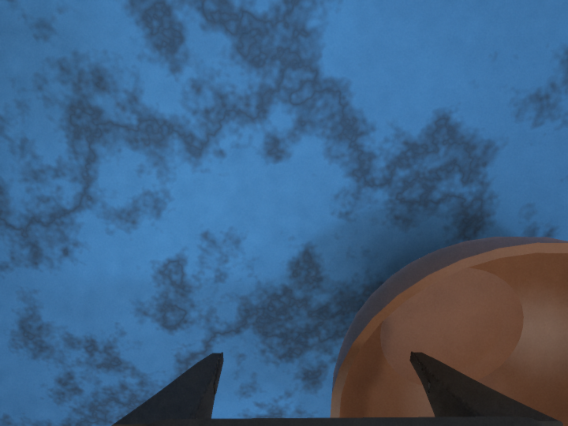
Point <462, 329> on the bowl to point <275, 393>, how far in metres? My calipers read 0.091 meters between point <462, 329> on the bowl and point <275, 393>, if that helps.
0.091 meters

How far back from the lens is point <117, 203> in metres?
0.131 meters

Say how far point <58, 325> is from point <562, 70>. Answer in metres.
0.226 meters

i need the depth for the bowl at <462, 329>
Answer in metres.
0.143 meters

